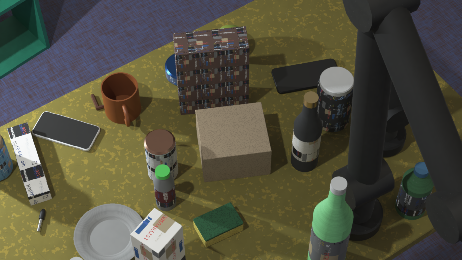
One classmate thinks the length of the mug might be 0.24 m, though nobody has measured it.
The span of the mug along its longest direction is 0.12 m.
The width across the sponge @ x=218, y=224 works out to 0.06 m.
